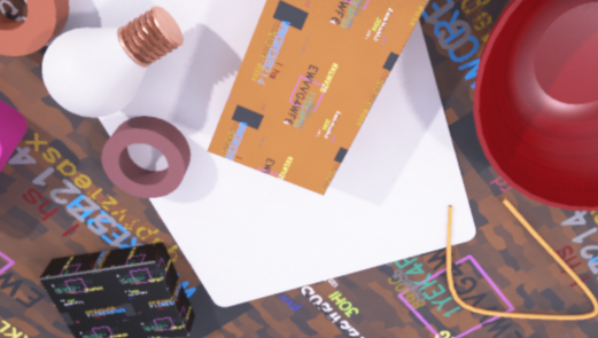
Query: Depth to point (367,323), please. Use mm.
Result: 481
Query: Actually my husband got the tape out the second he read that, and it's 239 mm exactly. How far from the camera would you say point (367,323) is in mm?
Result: 239
